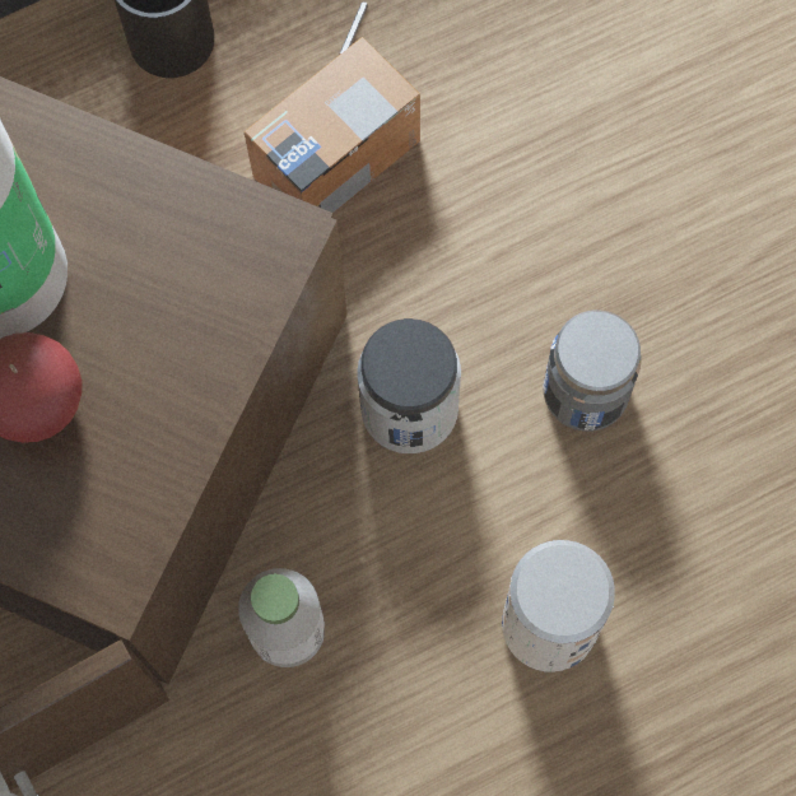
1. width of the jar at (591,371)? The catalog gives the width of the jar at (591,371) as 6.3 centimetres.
6.3 centimetres
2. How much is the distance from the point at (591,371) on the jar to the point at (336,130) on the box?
26.7 centimetres
